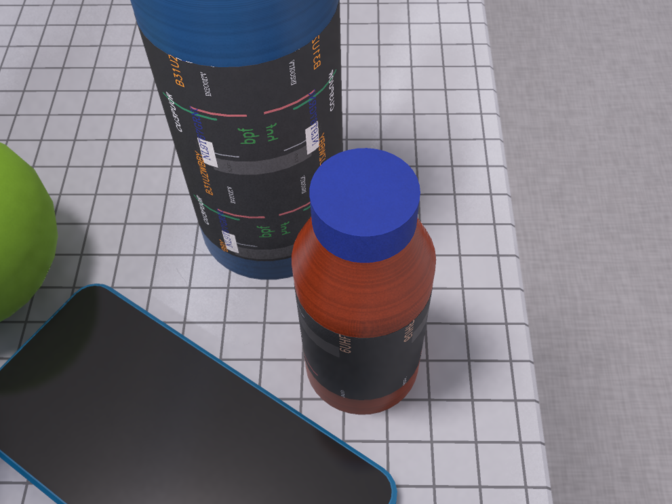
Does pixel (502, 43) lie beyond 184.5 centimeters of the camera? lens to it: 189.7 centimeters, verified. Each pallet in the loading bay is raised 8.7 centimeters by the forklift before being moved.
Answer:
Yes
